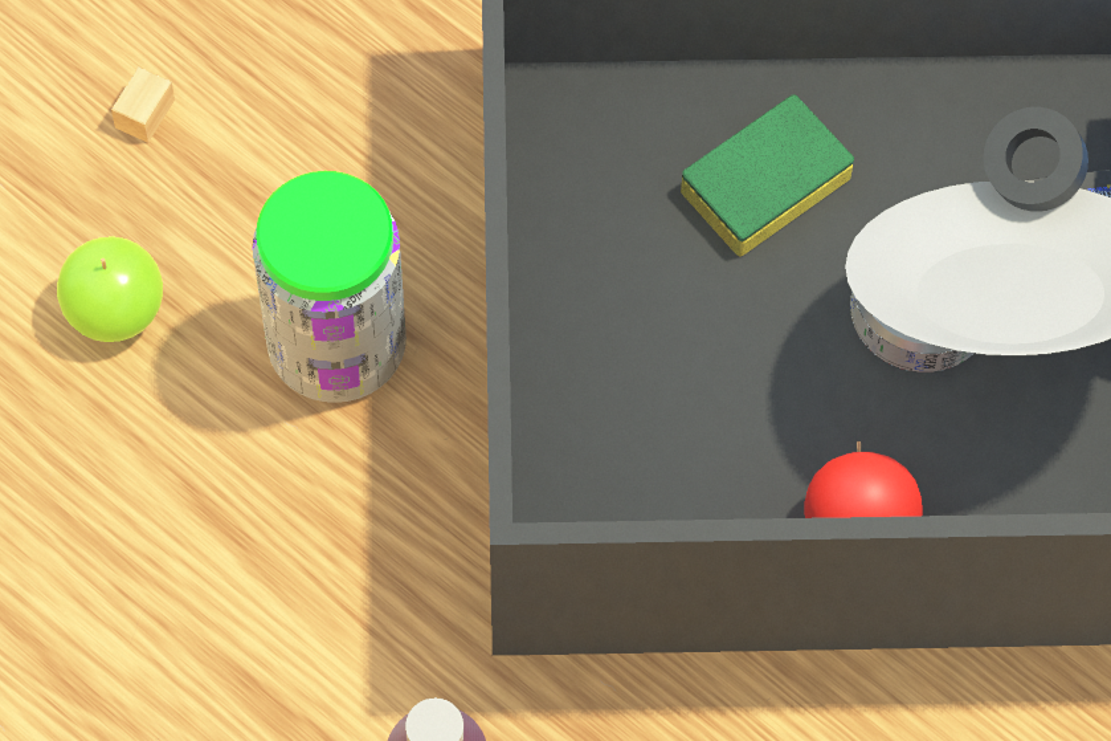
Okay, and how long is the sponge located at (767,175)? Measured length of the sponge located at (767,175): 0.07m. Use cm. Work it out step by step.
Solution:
True size = 7.0 cm (given)
There's nothing to calculate: the length is 7.0 cm.
